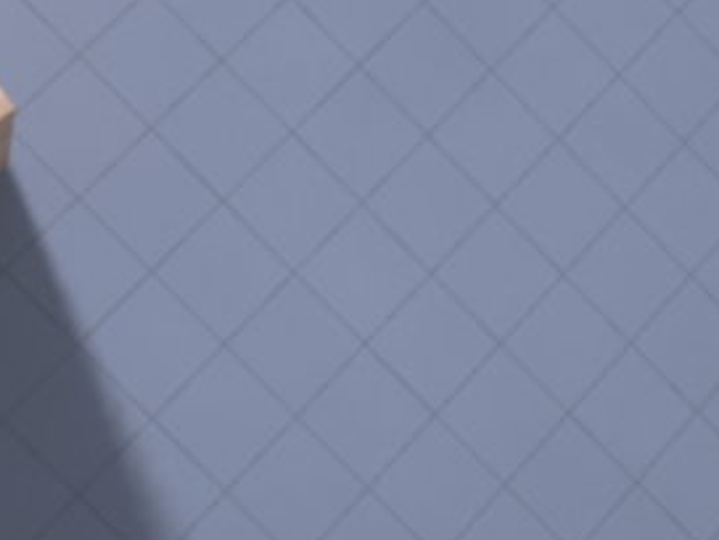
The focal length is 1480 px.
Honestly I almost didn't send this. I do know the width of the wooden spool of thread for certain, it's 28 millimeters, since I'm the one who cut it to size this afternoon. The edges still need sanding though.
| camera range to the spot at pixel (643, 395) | 198 millimeters |
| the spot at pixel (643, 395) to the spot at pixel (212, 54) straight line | 72 millimeters |
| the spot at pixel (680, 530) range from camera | 198 millimeters |
